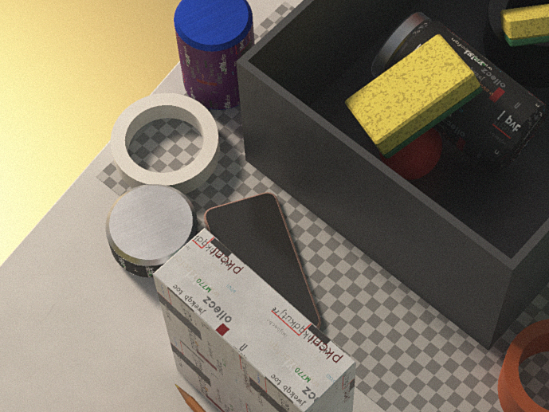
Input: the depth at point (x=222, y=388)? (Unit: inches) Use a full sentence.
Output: The distance from the camera to point (x=222, y=388) is 43.9 inches.
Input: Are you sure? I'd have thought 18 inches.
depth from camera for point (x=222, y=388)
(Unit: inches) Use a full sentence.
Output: Measured from the camera, point (x=222, y=388) is 43.9 inches away.
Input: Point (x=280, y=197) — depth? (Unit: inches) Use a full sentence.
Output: The range from the camera to point (x=280, y=197) is 50.6 inches.
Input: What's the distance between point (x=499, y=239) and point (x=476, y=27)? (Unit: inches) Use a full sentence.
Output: A straight line from point (x=499, y=239) to point (x=476, y=27) would be 9.6 inches long.
